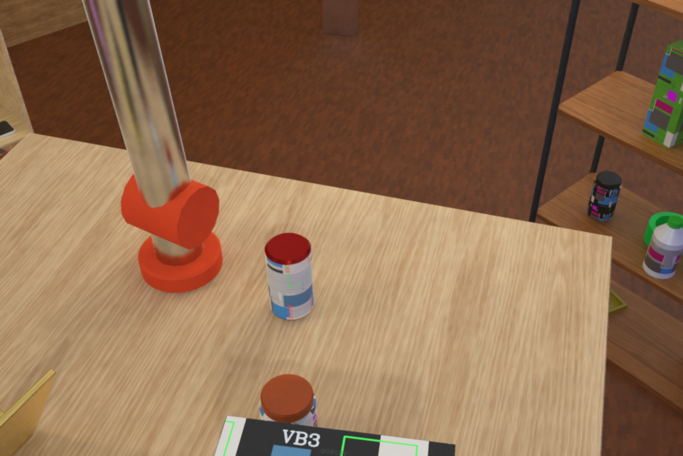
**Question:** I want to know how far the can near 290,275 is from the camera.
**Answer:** Approximately 108.6cm.

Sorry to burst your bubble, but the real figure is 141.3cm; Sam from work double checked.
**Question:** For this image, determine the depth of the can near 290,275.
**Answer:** That's 141.3cm.

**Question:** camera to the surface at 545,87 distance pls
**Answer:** It's 384.1cm away.

